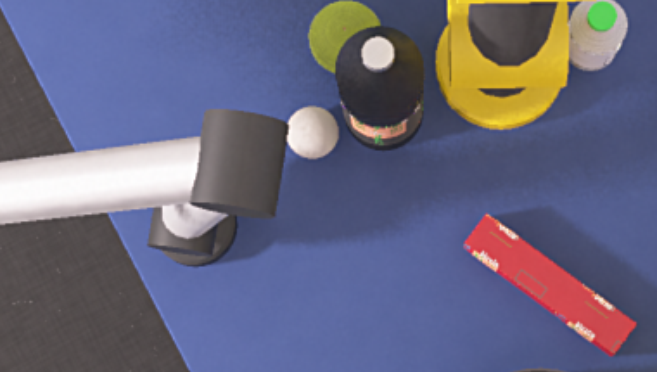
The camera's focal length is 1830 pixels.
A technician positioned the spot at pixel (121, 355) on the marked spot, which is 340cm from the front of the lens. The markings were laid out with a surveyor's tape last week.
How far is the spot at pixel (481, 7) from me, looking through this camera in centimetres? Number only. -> 205
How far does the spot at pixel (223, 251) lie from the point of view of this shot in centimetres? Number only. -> 243
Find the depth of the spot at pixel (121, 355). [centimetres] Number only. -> 340
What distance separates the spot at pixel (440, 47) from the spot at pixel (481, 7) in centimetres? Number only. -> 40
